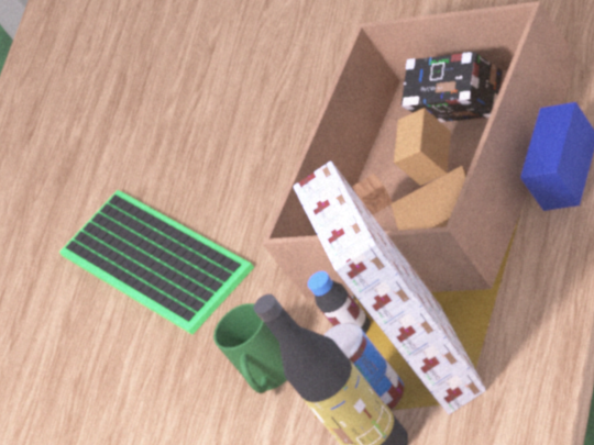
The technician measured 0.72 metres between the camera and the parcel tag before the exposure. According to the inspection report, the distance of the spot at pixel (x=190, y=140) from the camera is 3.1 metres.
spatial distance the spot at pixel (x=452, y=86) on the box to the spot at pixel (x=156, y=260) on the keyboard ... 0.38 metres.
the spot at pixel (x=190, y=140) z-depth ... 3.1 metres.
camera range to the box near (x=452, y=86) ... 2.83 metres.
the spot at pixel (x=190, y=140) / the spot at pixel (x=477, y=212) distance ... 0.52 metres.
